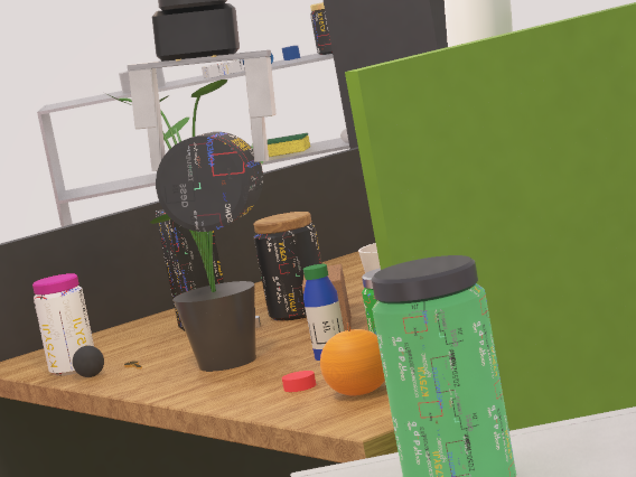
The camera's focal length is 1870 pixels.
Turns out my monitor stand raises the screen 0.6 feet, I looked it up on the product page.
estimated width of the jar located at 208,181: 0.3 feet
